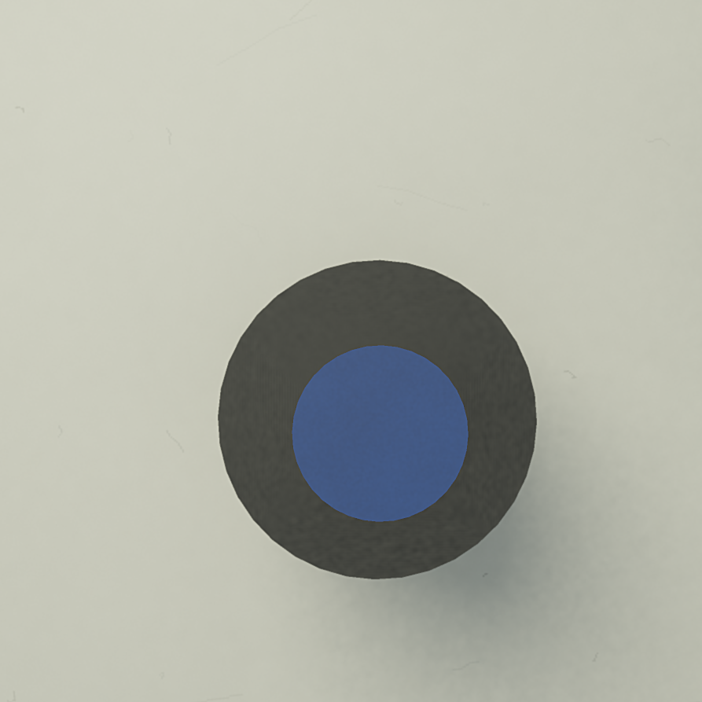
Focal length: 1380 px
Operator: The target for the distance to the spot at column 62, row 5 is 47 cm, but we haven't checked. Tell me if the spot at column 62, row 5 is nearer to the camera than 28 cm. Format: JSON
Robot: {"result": false}
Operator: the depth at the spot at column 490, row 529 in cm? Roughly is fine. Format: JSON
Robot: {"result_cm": 29}
